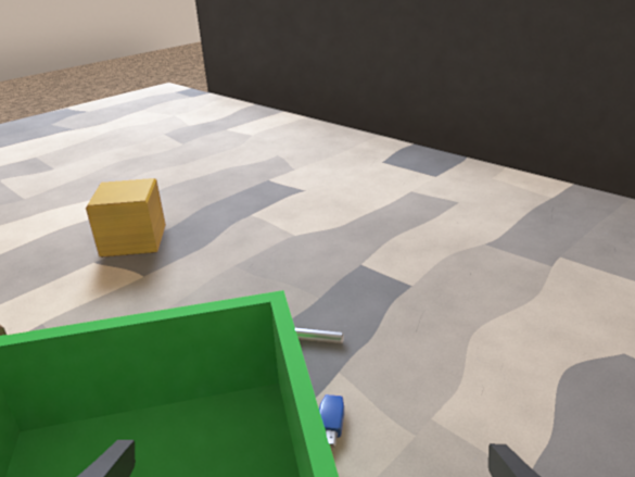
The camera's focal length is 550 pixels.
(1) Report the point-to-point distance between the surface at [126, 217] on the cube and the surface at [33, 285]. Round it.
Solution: ~7cm
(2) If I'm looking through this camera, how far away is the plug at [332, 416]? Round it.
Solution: 25cm.
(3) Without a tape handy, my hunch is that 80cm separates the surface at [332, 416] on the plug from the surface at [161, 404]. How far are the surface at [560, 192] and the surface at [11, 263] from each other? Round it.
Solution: It comes to 43cm.
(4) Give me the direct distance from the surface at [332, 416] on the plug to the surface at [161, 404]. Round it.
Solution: About 8cm.
